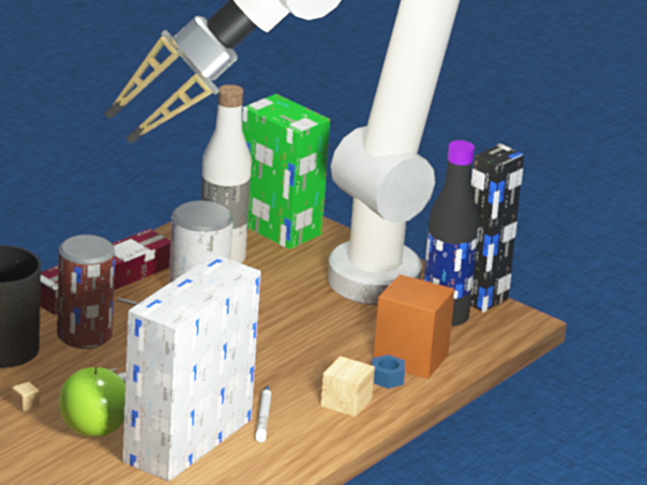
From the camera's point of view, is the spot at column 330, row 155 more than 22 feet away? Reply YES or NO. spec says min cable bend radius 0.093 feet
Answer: NO
